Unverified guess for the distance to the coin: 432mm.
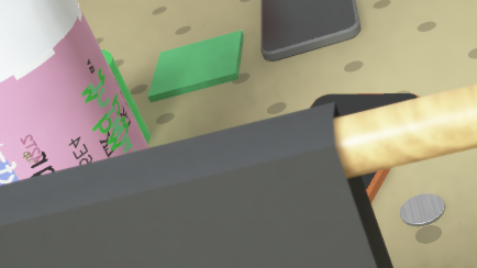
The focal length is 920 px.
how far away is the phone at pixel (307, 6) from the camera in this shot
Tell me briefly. Looks like 659mm.
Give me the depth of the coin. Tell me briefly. It's about 449mm away.
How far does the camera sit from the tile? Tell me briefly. 639mm, roughly.
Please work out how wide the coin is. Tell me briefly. Approximately 22mm.
